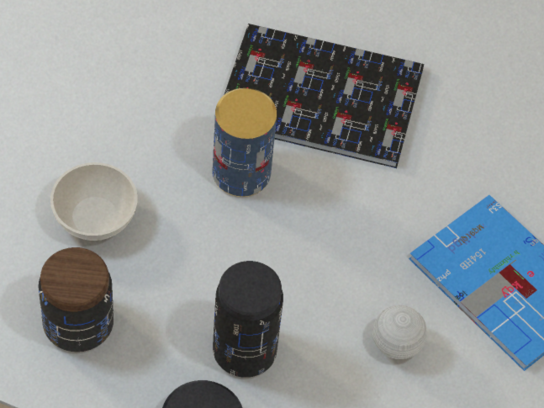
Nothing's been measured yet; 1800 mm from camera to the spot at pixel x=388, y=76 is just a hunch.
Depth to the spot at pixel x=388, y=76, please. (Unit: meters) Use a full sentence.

The distance from the camera to the spot at pixel x=388, y=76 is 2.04 m.

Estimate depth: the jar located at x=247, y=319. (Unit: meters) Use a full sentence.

The depth at the jar located at x=247, y=319 is 1.72 m.

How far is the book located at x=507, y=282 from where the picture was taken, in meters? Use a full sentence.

Relative to the camera, the book located at x=507, y=282 sits at a depth of 1.9 m.

